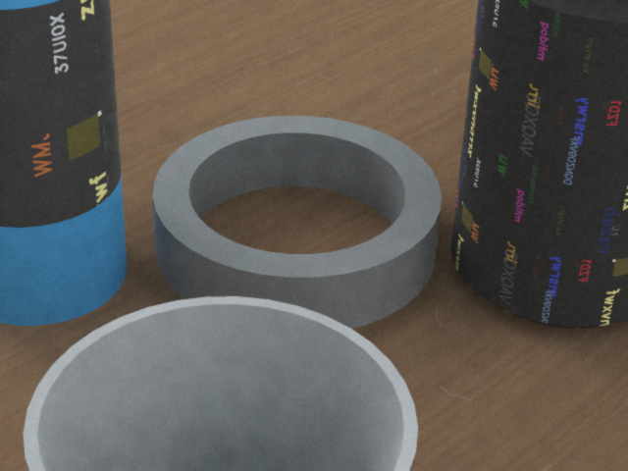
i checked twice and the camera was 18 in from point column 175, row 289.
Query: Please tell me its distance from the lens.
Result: 18 in
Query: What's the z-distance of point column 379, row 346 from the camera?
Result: 17.2 in
